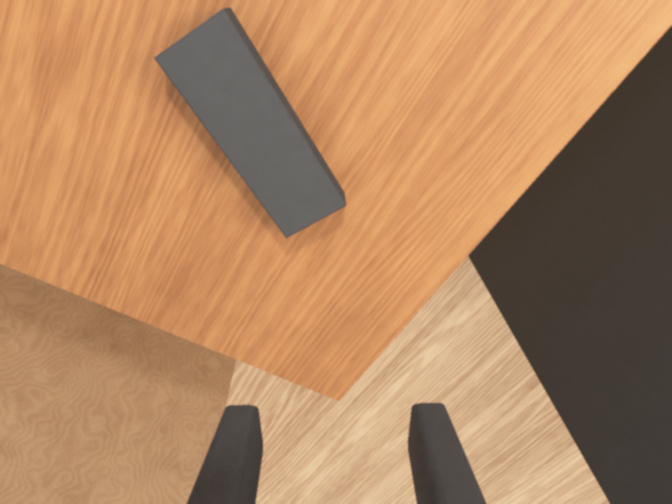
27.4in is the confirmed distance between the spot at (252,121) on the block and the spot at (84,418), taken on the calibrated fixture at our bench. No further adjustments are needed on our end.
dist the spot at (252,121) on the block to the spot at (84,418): 27.4in.
